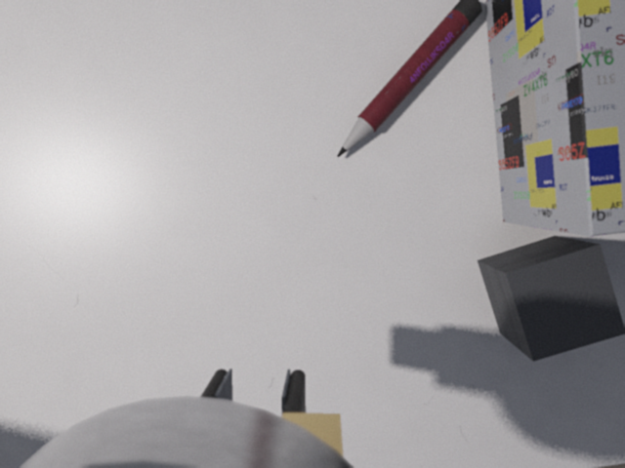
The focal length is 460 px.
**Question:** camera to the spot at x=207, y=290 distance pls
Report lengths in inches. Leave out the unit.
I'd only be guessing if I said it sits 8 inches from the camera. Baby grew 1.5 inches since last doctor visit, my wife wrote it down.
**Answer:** 10.3

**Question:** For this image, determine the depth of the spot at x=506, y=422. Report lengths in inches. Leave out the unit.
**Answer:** 10.3

